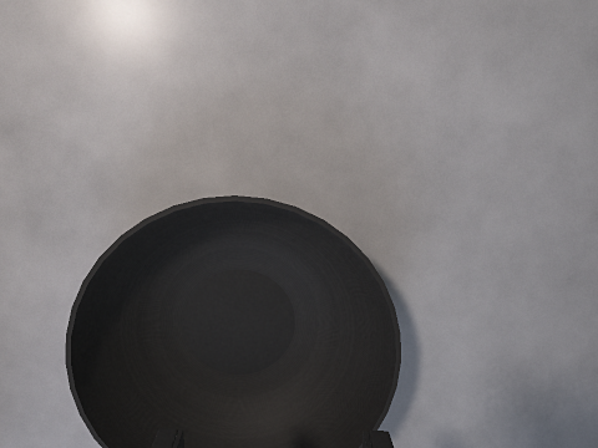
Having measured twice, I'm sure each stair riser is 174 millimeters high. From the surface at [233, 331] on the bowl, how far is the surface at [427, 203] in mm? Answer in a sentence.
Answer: As the crow flies, the surface at [233, 331] on the bowl to the surface at [427, 203] is 160 mm.
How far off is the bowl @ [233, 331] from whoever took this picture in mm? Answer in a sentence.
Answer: The distance from the camera to the bowl @ [233, 331] is 309 mm.
